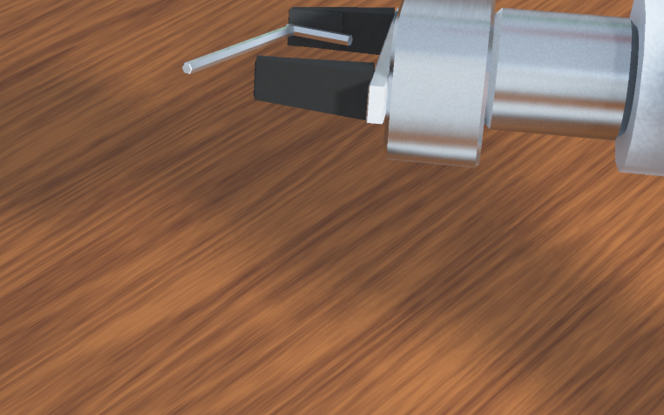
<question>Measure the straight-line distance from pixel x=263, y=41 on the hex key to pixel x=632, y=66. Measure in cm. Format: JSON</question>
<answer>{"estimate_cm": 14.2}</answer>
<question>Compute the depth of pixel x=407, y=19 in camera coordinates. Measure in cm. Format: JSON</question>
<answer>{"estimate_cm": 46.1}</answer>
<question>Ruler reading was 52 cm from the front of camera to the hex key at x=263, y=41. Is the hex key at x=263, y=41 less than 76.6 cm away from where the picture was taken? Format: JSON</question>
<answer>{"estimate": true}</answer>
